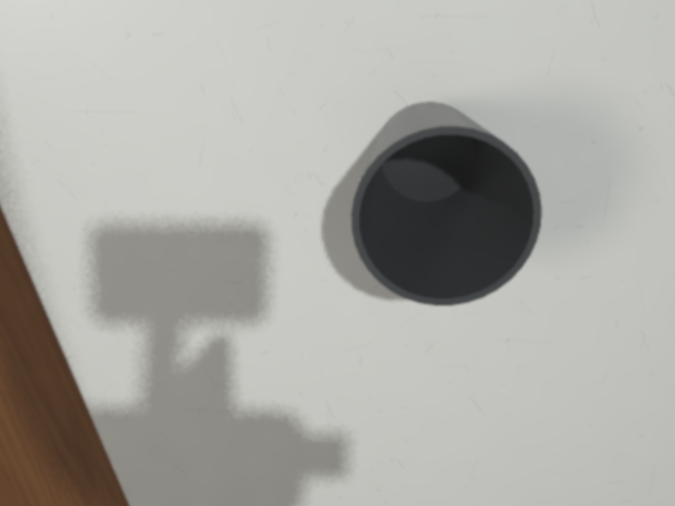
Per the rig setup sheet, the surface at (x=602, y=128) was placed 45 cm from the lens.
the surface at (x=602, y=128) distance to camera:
45 cm.
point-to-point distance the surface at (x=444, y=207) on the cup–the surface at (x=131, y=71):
17 cm.
